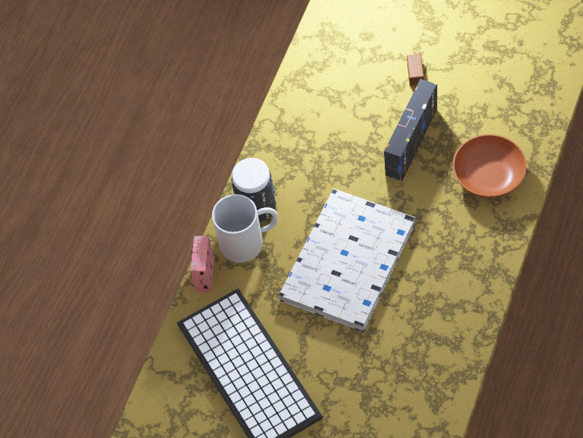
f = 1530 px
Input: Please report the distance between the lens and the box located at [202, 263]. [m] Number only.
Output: 2.76
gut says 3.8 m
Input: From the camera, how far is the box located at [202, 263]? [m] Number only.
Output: 2.76
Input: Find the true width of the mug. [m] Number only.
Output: 0.11
